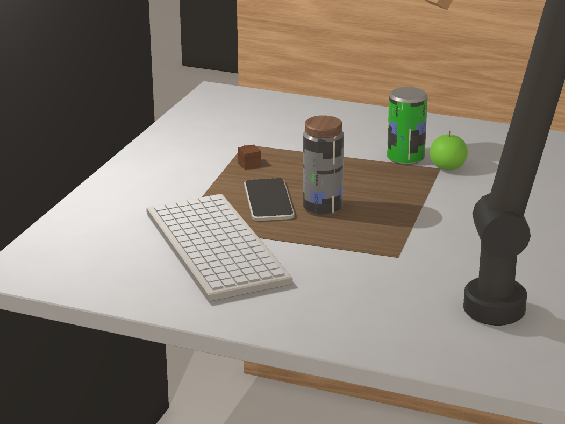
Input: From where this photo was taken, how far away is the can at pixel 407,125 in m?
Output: Roughly 2.3 meters
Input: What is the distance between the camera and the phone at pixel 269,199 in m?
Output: Roughly 2.2 meters
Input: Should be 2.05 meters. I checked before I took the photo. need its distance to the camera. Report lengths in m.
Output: 2.05 meters
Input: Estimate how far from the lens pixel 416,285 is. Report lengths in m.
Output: Roughly 1.83 meters
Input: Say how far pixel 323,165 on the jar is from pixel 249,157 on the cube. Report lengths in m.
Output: Roughly 0.21 meters
